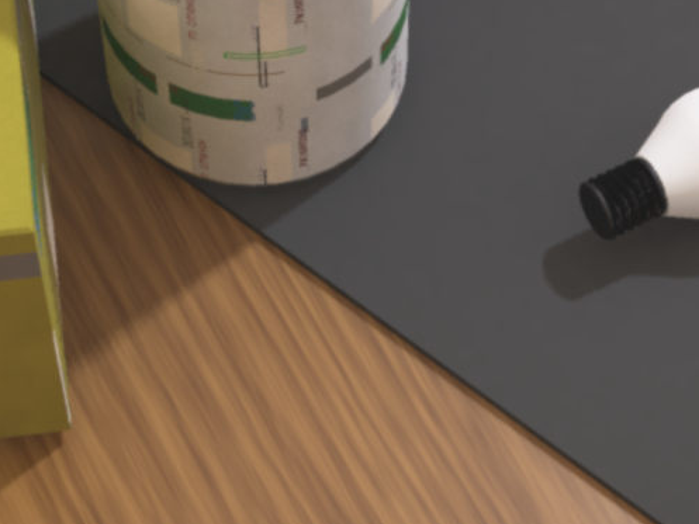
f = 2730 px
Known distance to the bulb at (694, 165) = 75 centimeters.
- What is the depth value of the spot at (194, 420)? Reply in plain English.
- 75 centimeters from the camera.
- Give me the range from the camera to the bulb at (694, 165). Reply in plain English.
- The stated value is 75 centimeters.
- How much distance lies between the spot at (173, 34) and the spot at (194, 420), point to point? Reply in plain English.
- 11 centimeters
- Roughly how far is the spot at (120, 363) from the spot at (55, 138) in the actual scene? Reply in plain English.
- Straight line: 8 centimeters.
